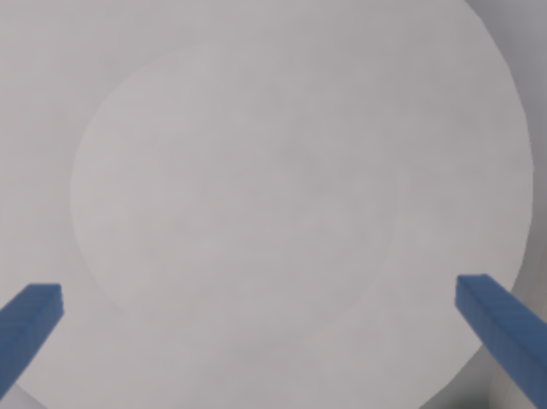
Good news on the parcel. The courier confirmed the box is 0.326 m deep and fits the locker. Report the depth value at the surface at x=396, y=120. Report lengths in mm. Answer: 203 millimeters
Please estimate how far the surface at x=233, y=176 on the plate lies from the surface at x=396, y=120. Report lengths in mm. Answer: 67 millimeters
